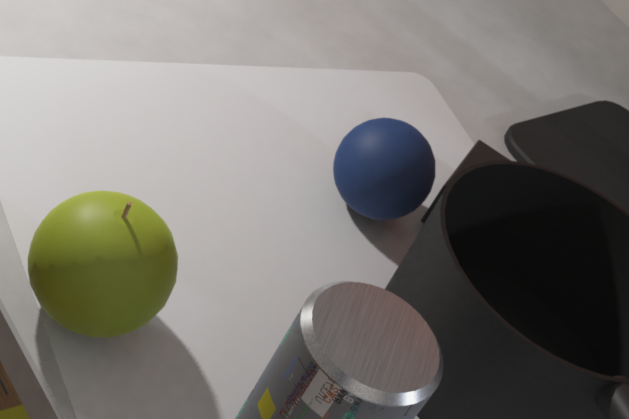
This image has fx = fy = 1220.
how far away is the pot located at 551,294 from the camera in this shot The depth of the pot located at 551,294 is 815 millimeters.
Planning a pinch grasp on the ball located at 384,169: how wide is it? The true width of the ball located at 384,169 is 66 millimeters.
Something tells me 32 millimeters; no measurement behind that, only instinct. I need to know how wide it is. Measured across, the ball located at 384,169 comes to 66 millimeters.
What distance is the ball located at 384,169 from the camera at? Measured from the camera, the ball located at 384,169 is 770 millimeters away.
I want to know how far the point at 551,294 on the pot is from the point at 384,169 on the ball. In the real scene, the point at 551,294 on the pot and the point at 384,169 on the ball are separated by 148 millimeters, point to point.
